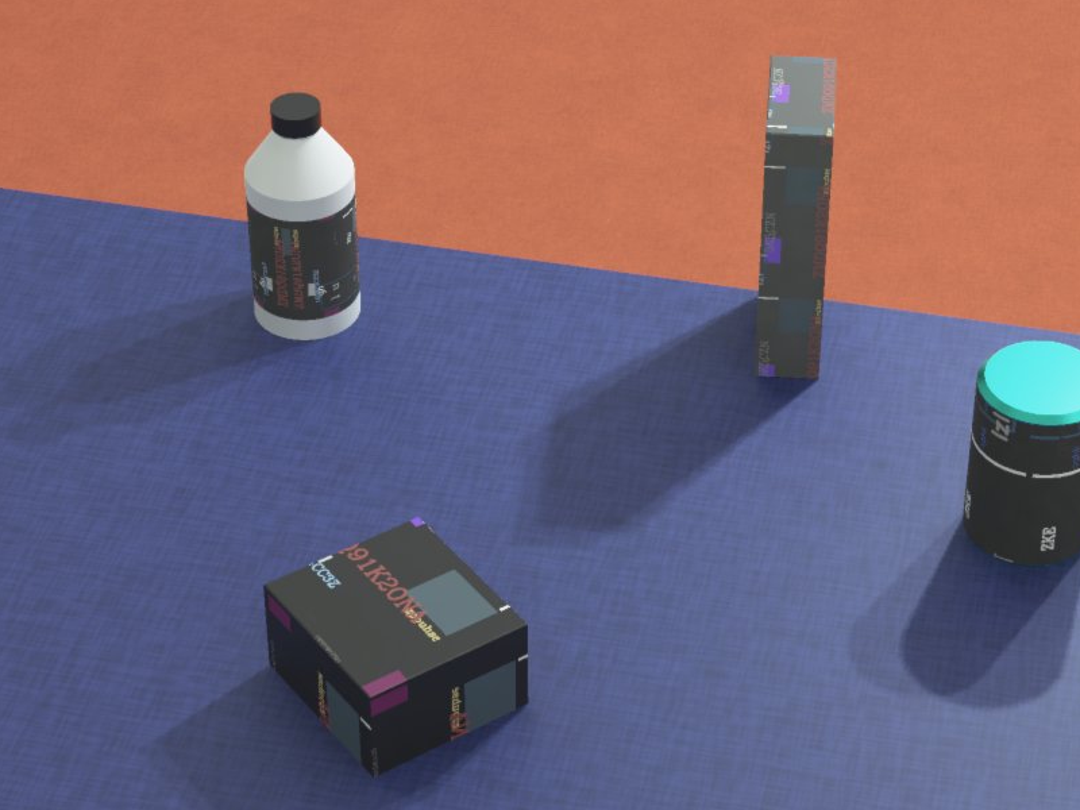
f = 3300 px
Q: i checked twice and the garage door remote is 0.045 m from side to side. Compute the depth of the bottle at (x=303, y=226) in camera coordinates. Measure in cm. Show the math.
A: Physical size ≈ 6.5 cm
Endpoints: (247, 219), (356, 213)
Apparent size = √((356 − 247)² + (219 − 213)²) = 109 px
Depth = focal length × physical size ÷ apparent size = 3300 × 6.5 ÷ 109 = 196.8 cm
